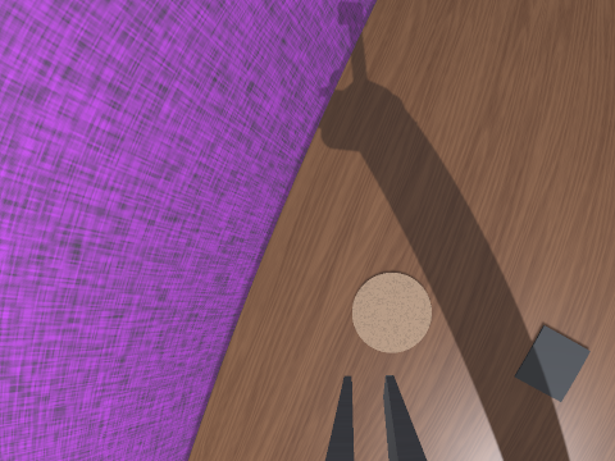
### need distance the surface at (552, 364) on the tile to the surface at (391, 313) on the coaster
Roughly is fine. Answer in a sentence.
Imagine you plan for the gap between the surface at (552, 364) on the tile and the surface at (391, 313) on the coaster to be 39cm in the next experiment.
The 3D distance between the surface at (552, 364) on the tile and the surface at (391, 313) on the coaster comes to 19cm.

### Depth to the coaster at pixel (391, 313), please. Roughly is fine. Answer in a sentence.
The depth of the coaster at pixel (391, 313) is 41cm.

